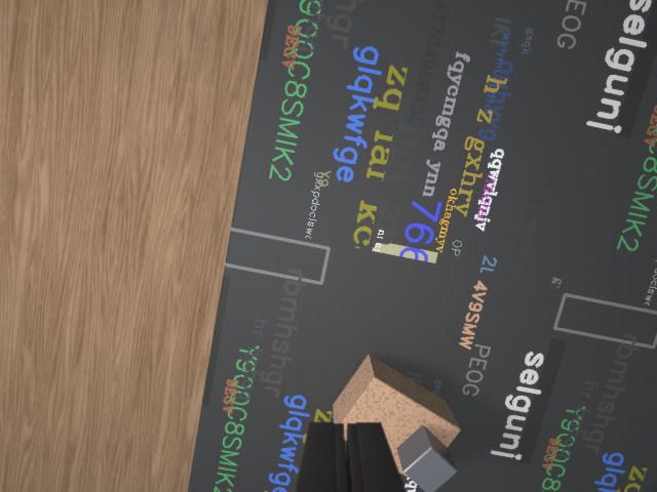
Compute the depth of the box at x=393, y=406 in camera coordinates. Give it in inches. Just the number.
12.3
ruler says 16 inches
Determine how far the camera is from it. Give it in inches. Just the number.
16
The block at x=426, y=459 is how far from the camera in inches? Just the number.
14.8
